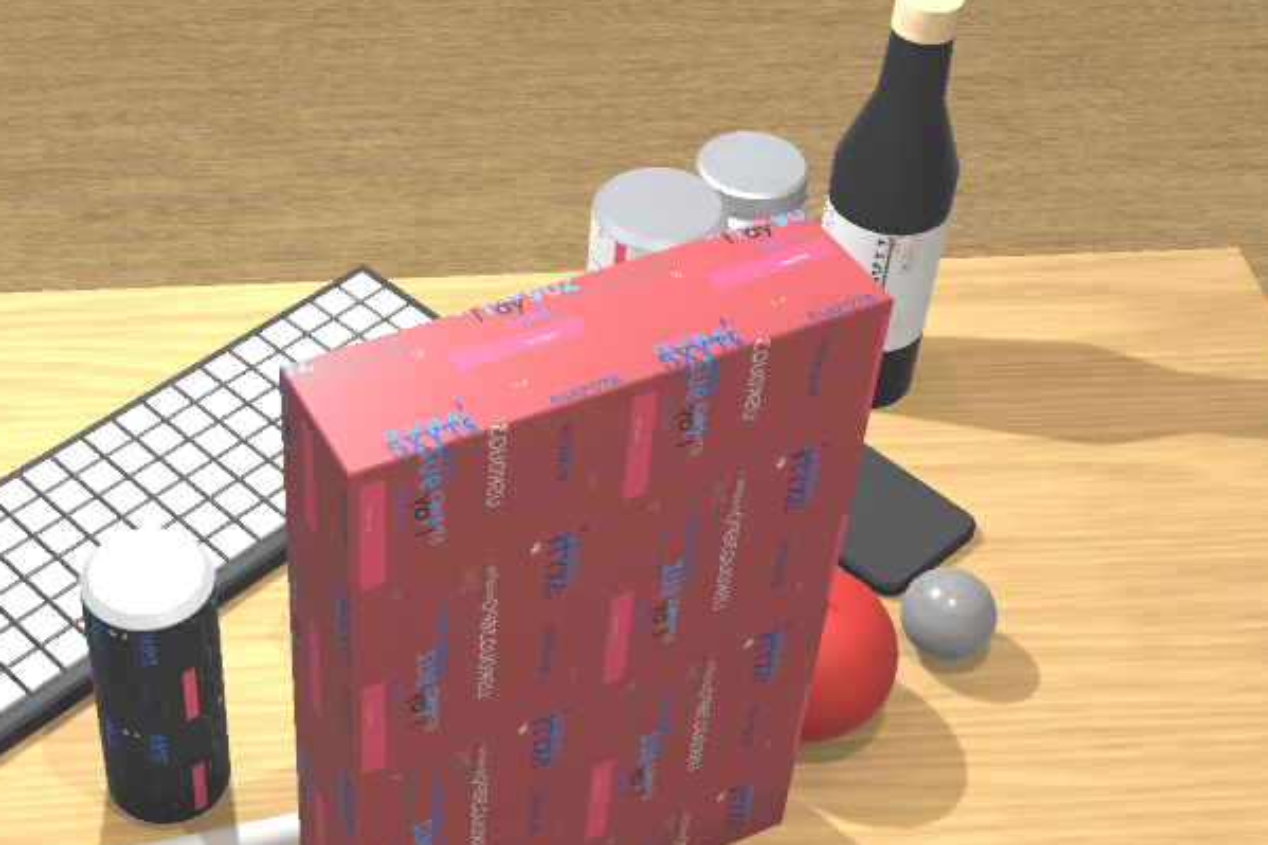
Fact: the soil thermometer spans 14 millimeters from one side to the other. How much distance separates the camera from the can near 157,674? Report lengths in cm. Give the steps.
Real size ≈ 5.0 cm
Opposite edges: (95, 685), (220, 667)
Size in the image = √((220 − 95)² + (685 − 667)²) = 126 px
Focal length ≈ 2100 px
Depth = focal length × real size / size in the image = 2100 × 5.0 / 126 = 83.3 cm
